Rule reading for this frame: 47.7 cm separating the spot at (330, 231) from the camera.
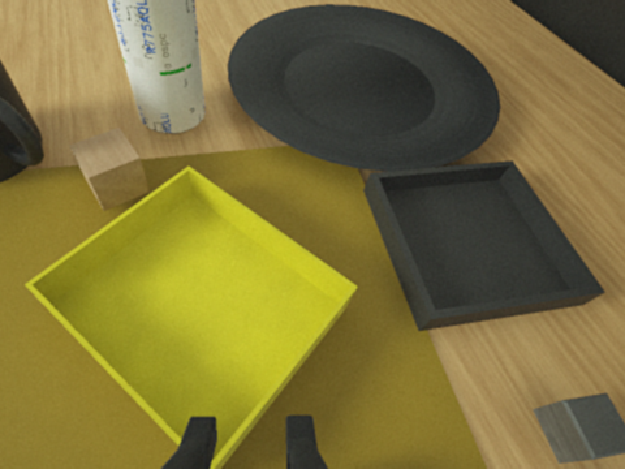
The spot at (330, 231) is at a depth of 47.7 cm.
